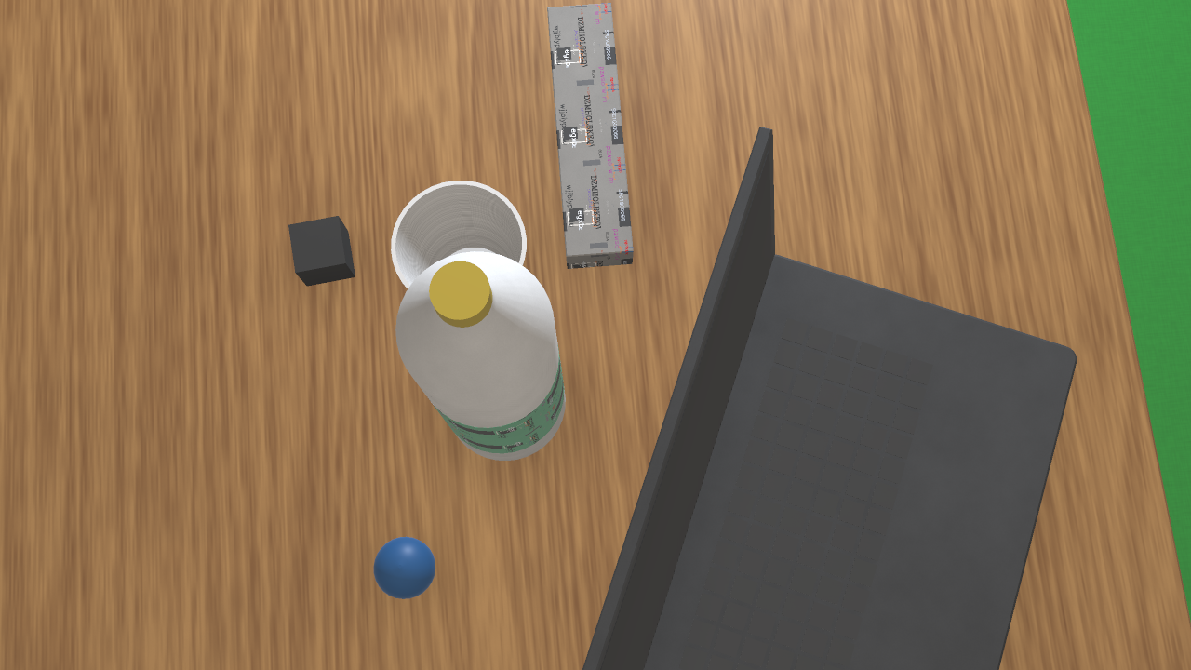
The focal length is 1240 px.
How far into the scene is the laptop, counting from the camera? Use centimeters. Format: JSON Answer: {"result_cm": 88.6}
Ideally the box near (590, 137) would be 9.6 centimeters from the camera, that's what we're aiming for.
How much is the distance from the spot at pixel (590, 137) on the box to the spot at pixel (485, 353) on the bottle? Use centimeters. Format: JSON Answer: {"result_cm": 32.5}
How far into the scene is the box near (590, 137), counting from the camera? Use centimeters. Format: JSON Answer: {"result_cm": 92.4}
